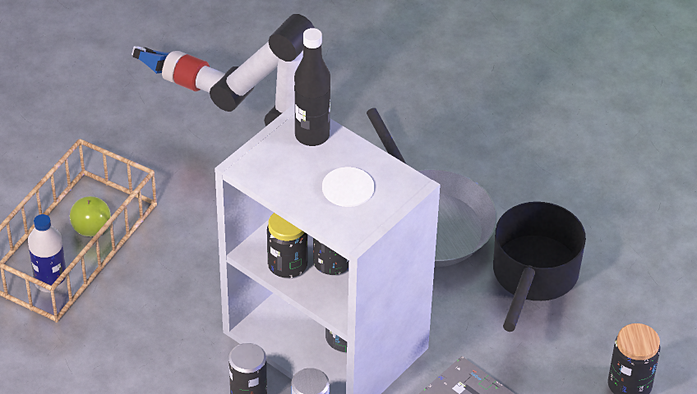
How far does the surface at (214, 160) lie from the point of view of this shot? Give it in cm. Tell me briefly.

The camera is 398 centimetres from the surface at (214, 160).

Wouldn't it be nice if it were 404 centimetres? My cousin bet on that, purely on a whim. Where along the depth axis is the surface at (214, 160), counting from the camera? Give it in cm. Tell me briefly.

Approximately 398 centimetres.

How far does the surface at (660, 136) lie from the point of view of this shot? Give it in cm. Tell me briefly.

Close to 404 centimetres.

